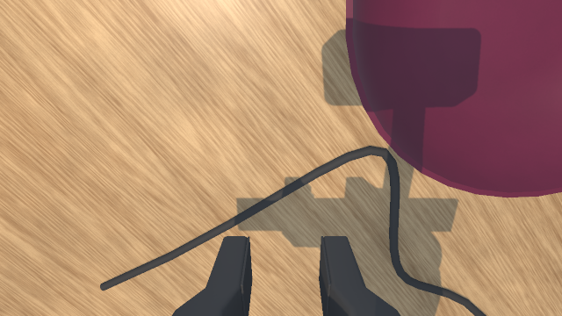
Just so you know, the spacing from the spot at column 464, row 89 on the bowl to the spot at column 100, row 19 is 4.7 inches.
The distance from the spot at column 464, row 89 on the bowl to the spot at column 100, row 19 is 4.7 inches.
